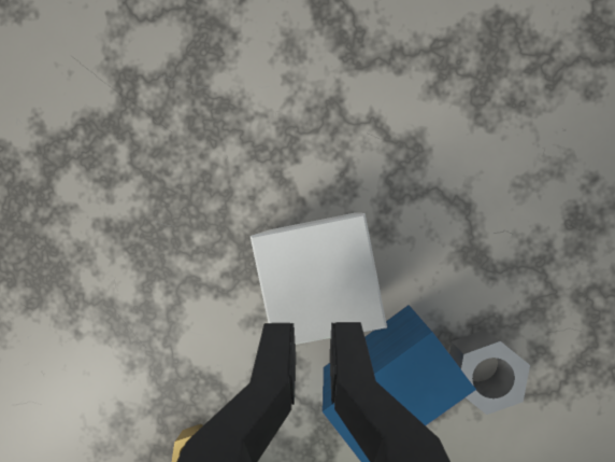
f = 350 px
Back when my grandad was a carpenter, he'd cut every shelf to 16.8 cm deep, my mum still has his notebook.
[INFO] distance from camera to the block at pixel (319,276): 13.8 cm
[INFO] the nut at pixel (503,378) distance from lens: 17.4 cm
